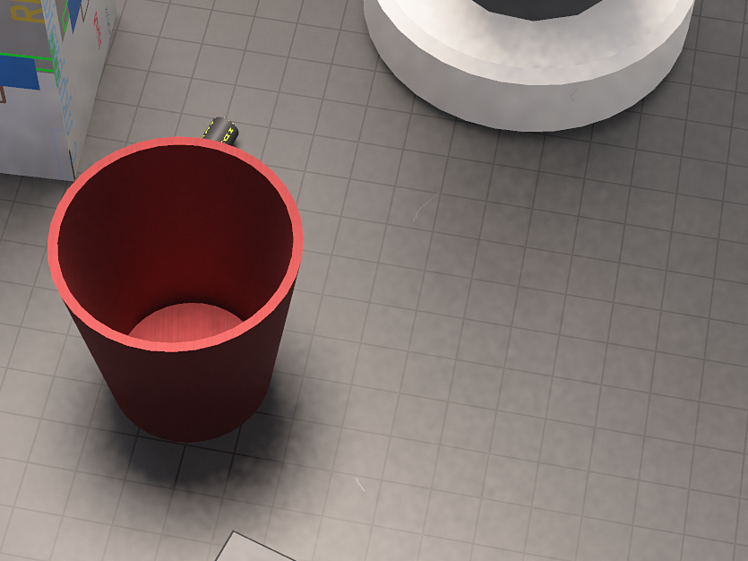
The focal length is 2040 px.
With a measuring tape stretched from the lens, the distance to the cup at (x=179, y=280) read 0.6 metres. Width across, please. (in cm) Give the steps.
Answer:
Distance from the camera ≈ 60.0 cm (your figure)
Opposite edges: (84, 338), (301, 224)
Apparent size = √((301 - 84)² + (338 - 224)²) = 245 px
True size = distance from the camera × apparent size / focal length = 60.0 × 245 / 2040 = 7.2 cm
